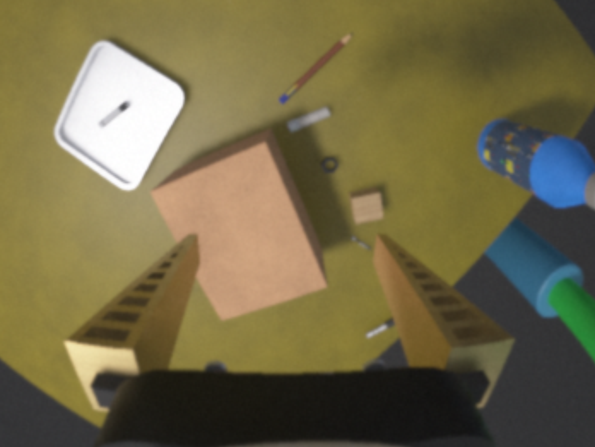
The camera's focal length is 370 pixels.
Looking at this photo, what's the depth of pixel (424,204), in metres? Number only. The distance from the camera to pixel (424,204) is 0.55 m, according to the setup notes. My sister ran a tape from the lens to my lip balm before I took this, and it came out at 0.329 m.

0.55

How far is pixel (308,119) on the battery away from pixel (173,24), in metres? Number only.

0.231

